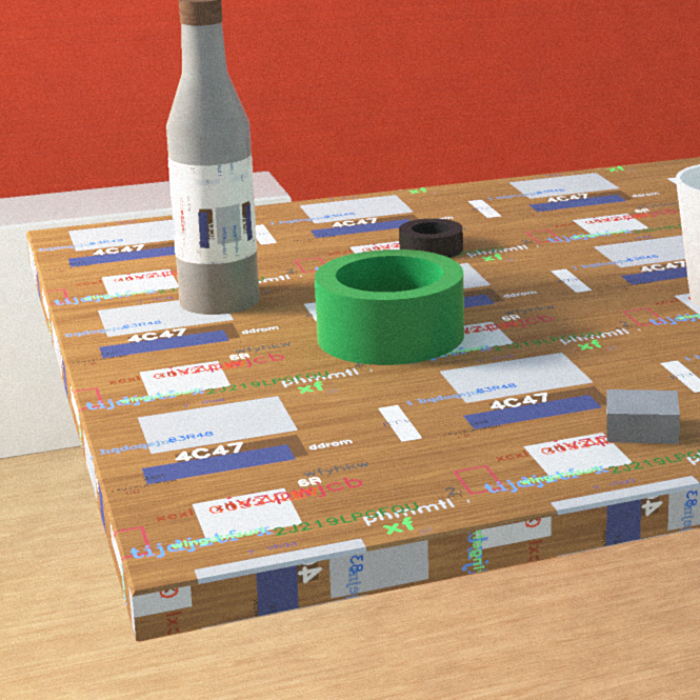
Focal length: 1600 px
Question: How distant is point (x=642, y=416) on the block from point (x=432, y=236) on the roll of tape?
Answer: 37.4 cm

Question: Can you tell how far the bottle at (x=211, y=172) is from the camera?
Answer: 115.2 cm

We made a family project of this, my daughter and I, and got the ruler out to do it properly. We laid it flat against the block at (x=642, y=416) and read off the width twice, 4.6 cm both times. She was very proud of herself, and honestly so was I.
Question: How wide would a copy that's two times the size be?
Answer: 9.2 cm

